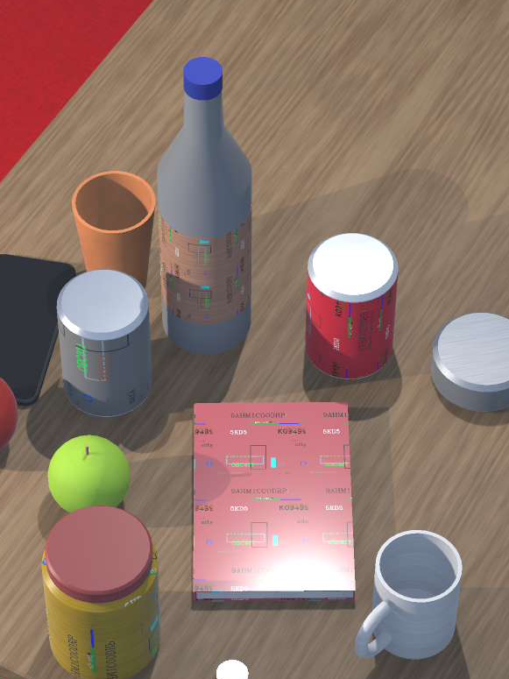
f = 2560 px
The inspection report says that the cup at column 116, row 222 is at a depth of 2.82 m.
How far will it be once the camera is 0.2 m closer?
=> That comes to 2.62 m.
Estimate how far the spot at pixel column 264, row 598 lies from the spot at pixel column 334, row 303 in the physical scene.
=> It comes to 0.32 m.
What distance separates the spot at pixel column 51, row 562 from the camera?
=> 2.42 m.
